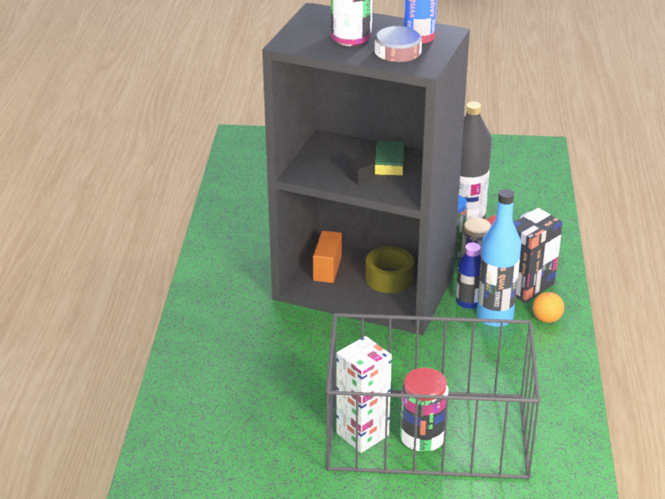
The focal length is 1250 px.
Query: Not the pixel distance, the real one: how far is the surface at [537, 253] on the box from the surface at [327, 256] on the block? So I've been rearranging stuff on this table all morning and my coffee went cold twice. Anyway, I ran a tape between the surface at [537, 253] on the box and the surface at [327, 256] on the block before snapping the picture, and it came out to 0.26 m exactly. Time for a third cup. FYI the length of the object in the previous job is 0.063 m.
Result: 0.26 m.
